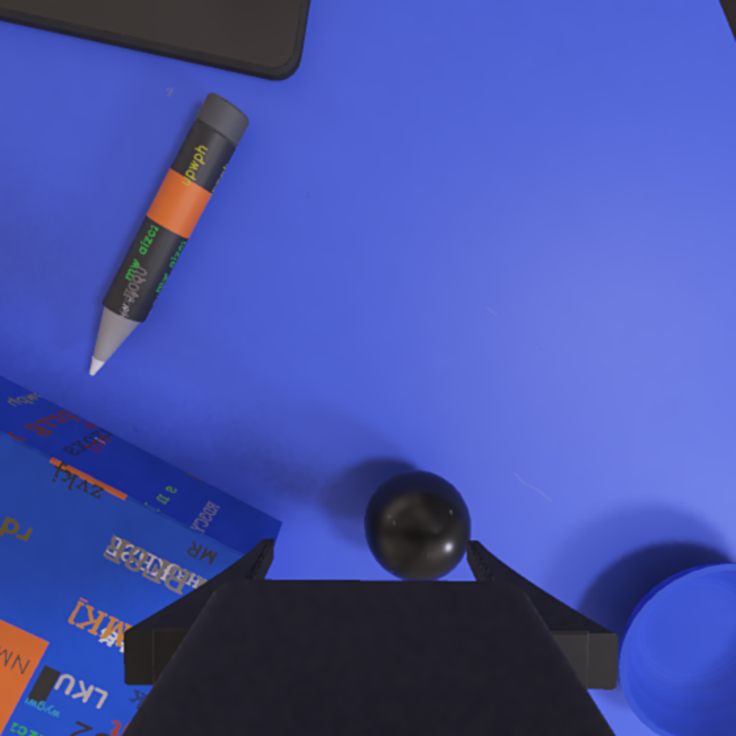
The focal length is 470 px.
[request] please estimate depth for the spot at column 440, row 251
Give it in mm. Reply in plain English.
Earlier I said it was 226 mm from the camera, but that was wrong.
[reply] Measured from the camera, the spot at column 440, row 251 is 192 mm away.
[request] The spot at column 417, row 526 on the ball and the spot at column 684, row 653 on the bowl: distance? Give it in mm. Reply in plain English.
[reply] A straight line from the spot at column 417, row 526 on the ball to the spot at column 684, row 653 on the bowl would be 161 mm long.
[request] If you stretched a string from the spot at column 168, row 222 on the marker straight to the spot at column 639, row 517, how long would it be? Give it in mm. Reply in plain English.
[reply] Taking depth into account, the spot at column 168, row 222 on the marker and the spot at column 639, row 517 are 235 mm apart.
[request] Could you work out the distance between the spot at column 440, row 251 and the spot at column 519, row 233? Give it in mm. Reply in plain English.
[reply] The spot at column 440, row 251 and the spot at column 519, row 233 are 33 mm apart.
